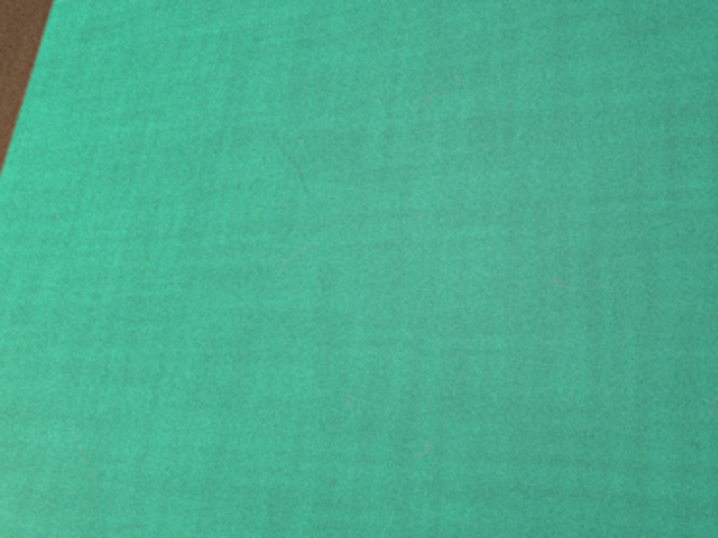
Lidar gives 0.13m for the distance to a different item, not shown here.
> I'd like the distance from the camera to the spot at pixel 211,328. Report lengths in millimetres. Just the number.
256
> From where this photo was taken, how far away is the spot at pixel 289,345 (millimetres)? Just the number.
246
